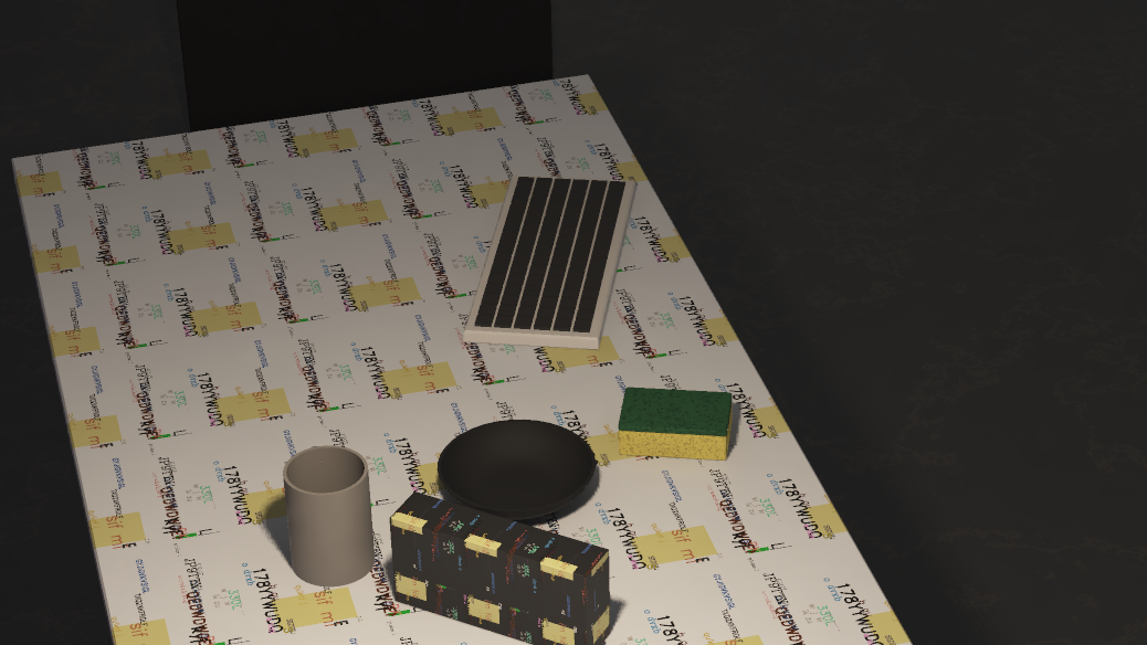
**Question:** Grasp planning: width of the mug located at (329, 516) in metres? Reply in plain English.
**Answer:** Something like 0.07 m.

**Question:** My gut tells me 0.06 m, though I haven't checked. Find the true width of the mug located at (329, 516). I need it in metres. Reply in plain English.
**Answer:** Maybe 0.07 m.

